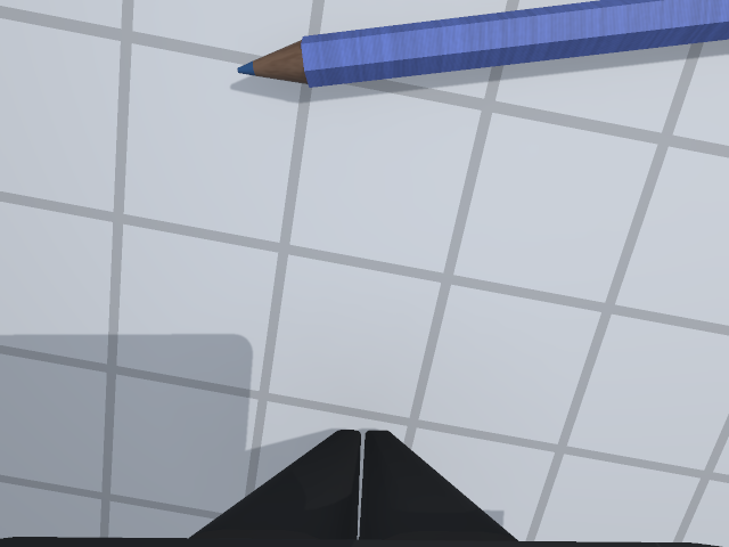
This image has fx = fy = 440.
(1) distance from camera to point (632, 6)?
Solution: roughly 75 mm
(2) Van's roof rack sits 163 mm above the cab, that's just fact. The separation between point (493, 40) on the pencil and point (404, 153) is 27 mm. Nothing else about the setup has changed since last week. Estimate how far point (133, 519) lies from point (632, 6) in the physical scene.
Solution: roughly 167 mm
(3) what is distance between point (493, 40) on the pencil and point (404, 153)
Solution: 27 mm
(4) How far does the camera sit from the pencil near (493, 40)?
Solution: roughly 83 mm
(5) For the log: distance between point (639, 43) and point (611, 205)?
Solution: roughly 32 mm
